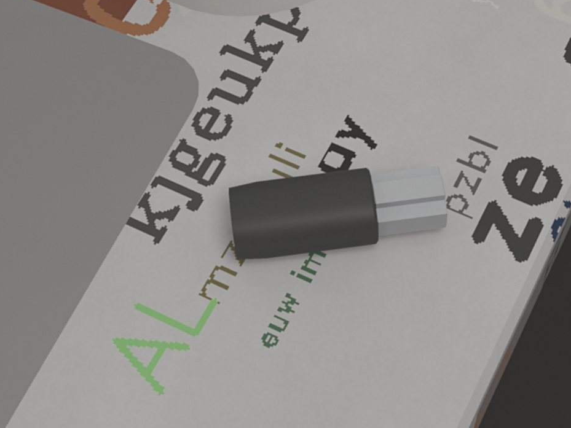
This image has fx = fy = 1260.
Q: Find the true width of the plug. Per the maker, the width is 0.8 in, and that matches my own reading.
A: 0.8 in
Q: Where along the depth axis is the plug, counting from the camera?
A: Around 13 in
